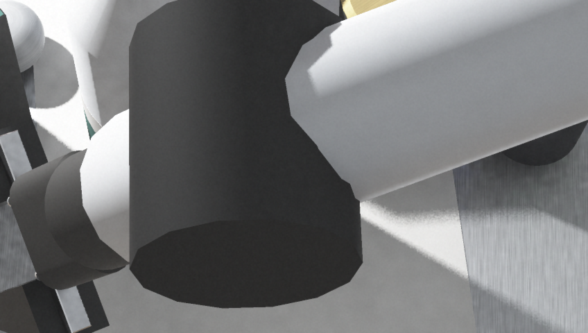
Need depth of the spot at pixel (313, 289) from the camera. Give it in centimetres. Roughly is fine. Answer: 81 centimetres
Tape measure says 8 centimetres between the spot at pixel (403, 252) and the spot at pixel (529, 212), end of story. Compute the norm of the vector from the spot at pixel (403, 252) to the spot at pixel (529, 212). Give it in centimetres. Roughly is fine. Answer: 8 centimetres
